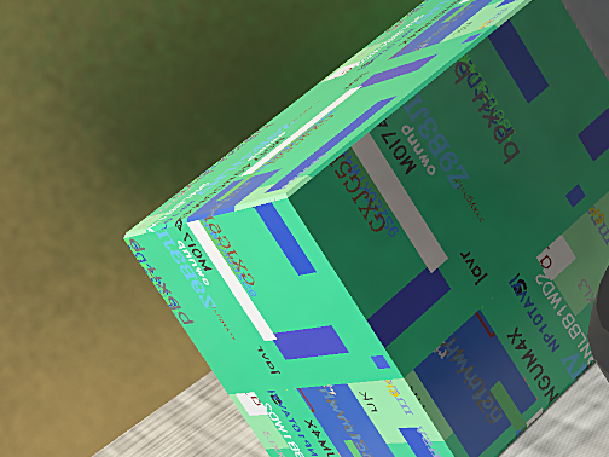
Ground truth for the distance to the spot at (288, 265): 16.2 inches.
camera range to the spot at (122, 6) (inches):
23.2
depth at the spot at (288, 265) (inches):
16.2
